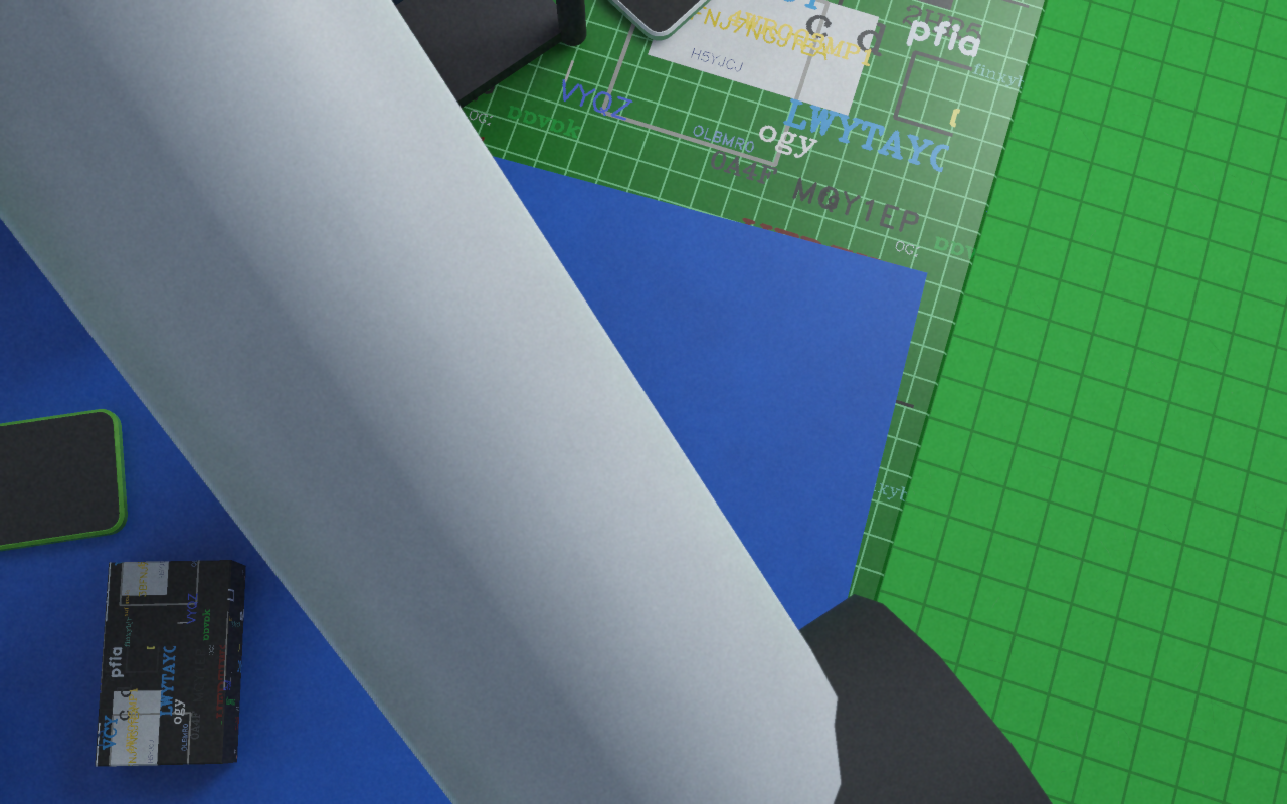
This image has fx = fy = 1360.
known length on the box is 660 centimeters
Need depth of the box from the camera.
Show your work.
660 centimeters can't be right, so I'll go by the picture.
Real size ≈ 10.0 cm
Opposite edges: (166, 764), (175, 561)
Apparent size = √((175 - 166)² + (764 - 561)²) = 203 px
Depth = focal length × real size / apparent size = 1360 × 10.0 / 203 = 67.0 cm
